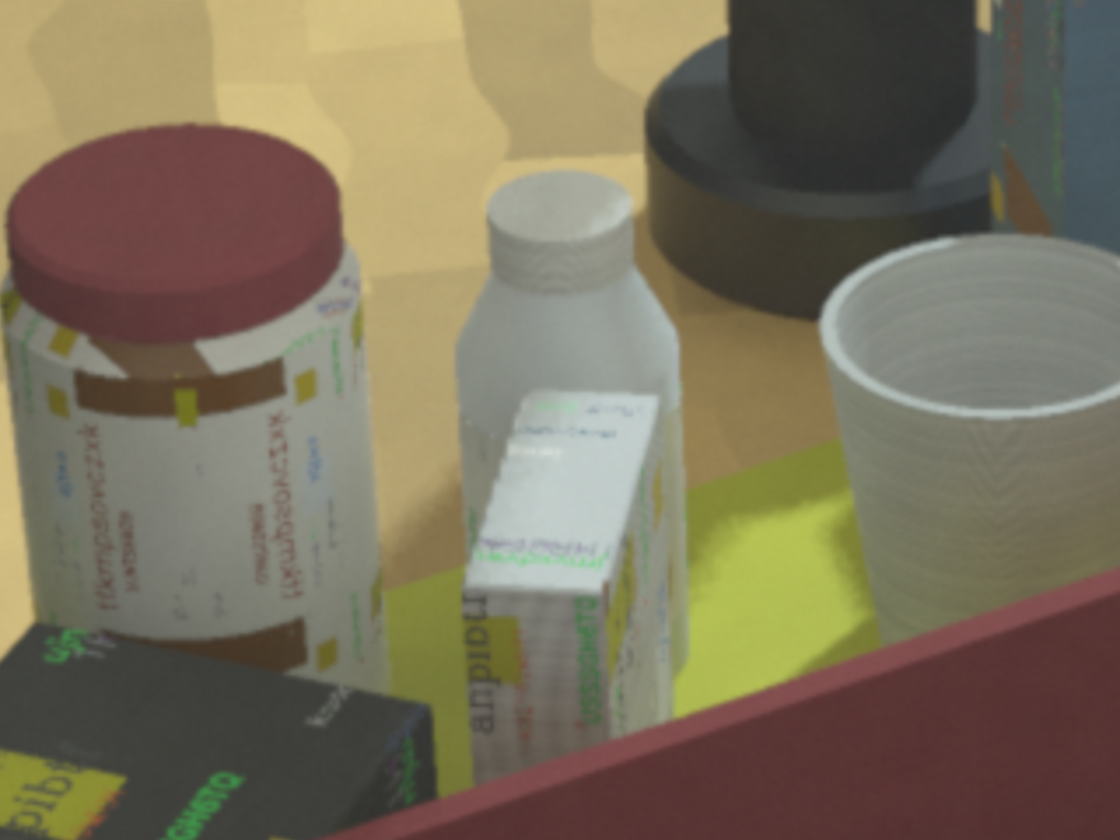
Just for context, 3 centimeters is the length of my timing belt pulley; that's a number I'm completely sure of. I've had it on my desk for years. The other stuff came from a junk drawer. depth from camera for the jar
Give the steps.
True size ≈ 10.9 cm
Edge pixels: (168, 128), (206, 655)
Size in pixels = √((206 − 168)² + (655 − 128)²) = 528 px
Focal length ≈ 5620 px
Depth = focal length × true size ÷ size in pixels = 5620 × 10.9 ÷ 528 = 116.0 cm
